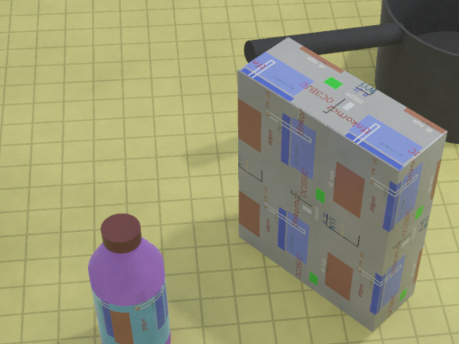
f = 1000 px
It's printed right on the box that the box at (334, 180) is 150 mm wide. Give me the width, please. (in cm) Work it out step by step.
Actual size = 15.0 cm (given)
So the width is 15.0 cm.
